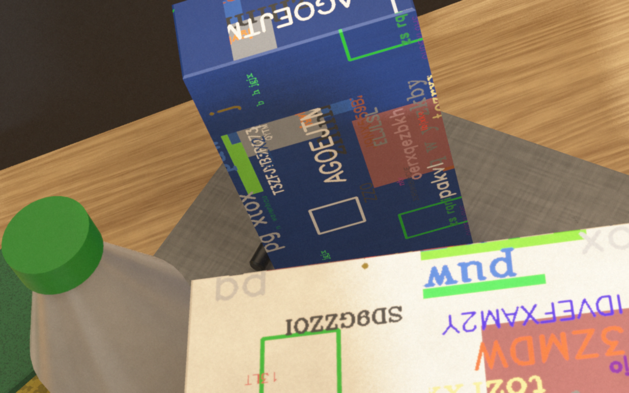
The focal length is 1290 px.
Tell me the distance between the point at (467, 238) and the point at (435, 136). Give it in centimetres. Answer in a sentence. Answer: The distance from the point at (467, 238) to the point at (435, 136) is 7.6 centimeters.
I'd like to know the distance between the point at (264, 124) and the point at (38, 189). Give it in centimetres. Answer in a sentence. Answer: The point at (264, 124) and the point at (38, 189) are 24.4 centimeters apart.
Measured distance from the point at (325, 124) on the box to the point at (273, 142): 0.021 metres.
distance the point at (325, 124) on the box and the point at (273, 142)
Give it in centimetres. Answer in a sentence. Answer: Measured point to point, the point at (325, 124) on the box and the point at (273, 142) are 2.1 centimeters apart.
